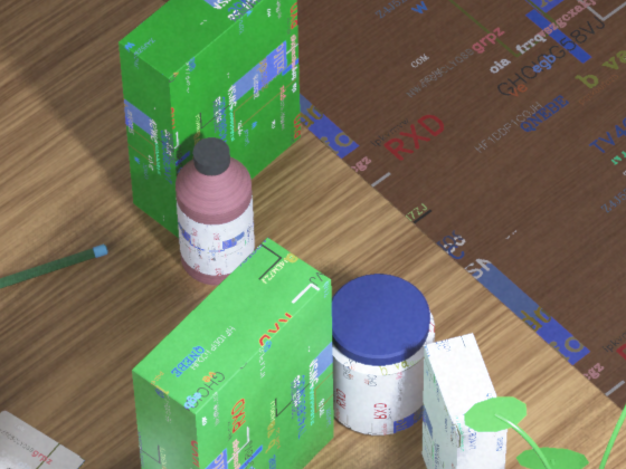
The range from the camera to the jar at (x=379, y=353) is 289 cm.
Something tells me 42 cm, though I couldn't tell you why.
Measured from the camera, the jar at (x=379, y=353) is 289 cm away.
